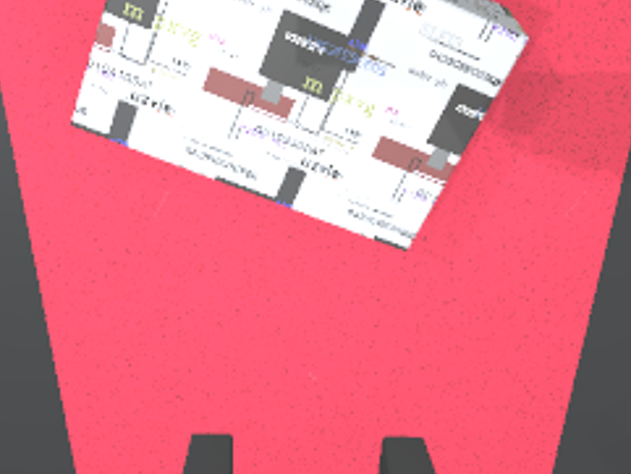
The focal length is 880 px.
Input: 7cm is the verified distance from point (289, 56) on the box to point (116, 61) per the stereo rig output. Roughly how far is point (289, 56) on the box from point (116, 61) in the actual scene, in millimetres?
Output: 70 millimetres
